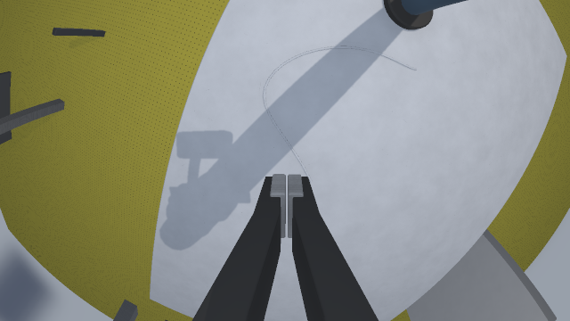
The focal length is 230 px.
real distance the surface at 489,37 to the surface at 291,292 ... 30.7 inches
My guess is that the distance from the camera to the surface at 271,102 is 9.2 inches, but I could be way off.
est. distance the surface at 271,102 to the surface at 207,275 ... 18.5 inches
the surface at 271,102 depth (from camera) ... 14.2 inches
